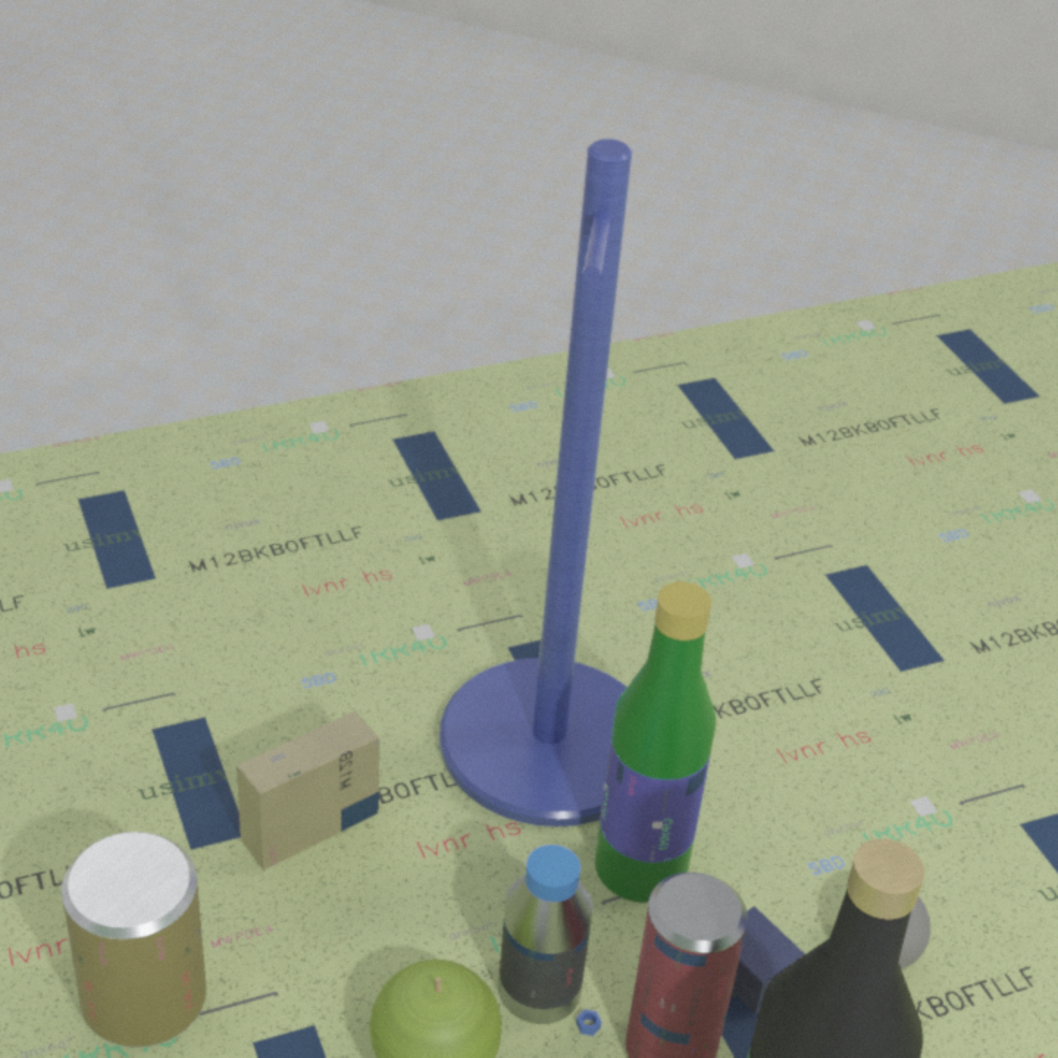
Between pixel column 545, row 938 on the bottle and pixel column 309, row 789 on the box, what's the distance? 19.1 cm.
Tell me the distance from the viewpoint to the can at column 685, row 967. 94.2 cm.
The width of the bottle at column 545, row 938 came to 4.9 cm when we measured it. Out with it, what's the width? 4.9 cm.
